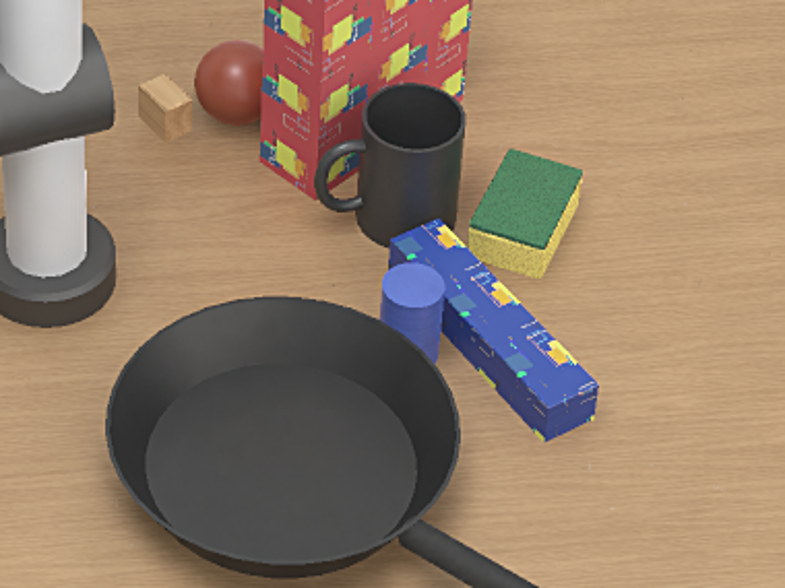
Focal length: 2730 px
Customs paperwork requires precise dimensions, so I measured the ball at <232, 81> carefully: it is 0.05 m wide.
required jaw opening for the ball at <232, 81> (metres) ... 0.05
